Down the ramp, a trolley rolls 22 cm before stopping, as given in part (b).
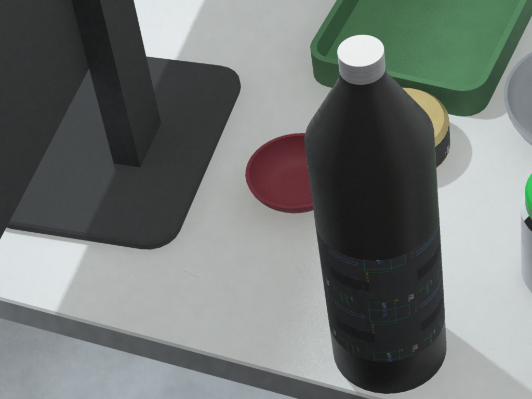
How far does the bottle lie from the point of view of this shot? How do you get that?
True size ≈ 8.6 cm
Edges: (314, 217), (438, 210)
Size in pixels = √((438 - 314)² + (217 - 210)²) = 124 px
Focal length ≈ 1700 px
Depth = focal length · true size / size in pixels = 1700 · 8.6 / 124 = 117.9 cm
